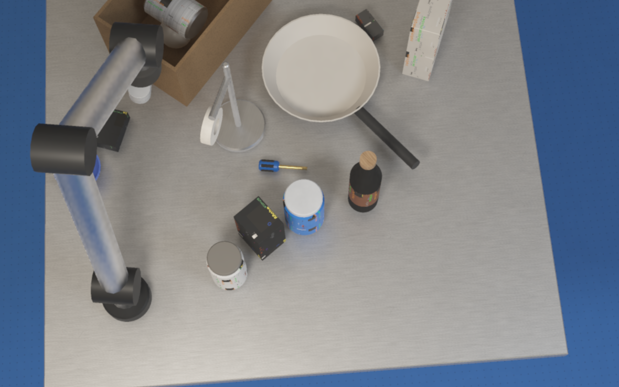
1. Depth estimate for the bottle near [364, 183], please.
183 cm
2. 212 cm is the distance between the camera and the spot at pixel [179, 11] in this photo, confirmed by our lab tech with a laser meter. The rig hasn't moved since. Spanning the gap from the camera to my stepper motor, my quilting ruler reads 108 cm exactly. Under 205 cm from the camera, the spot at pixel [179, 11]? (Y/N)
N
